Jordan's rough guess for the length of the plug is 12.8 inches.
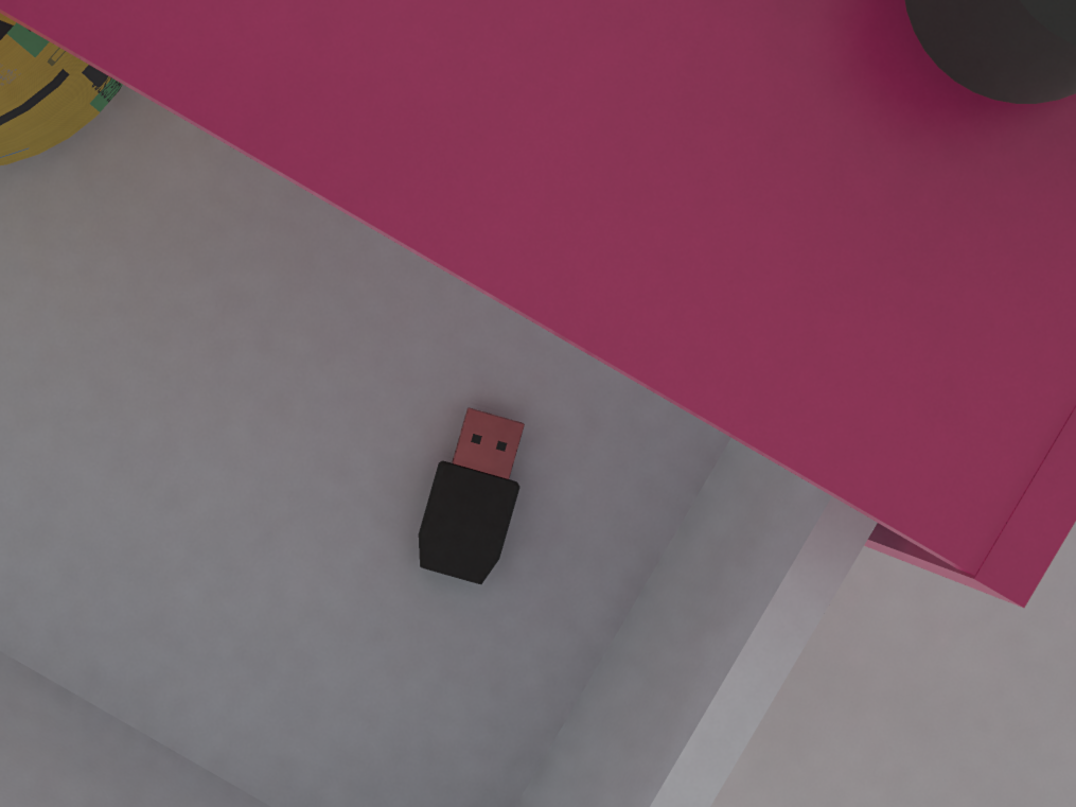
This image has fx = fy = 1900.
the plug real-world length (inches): 1.3
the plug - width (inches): 0.7
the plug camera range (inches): 15.1
